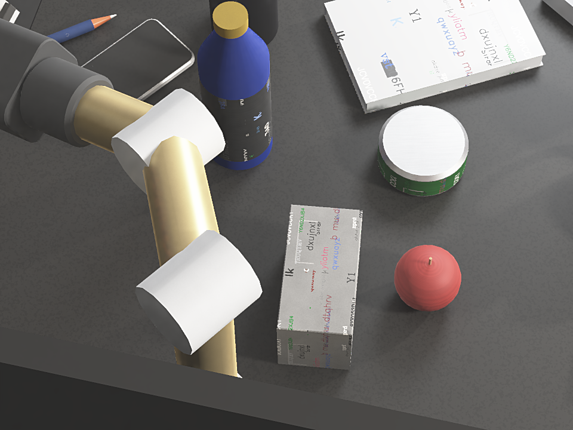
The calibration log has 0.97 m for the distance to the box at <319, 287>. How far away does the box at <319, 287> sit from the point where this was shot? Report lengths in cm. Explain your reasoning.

Distance = 97.0 cm (from the question)
No estimate is needed, so the answer is 97.0 cm.
